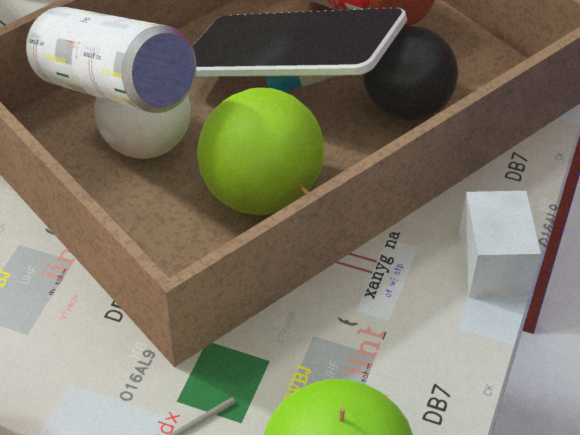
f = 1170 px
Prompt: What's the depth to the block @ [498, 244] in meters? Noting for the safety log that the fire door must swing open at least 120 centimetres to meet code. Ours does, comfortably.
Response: 0.725

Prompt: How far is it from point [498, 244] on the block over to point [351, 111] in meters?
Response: 0.182

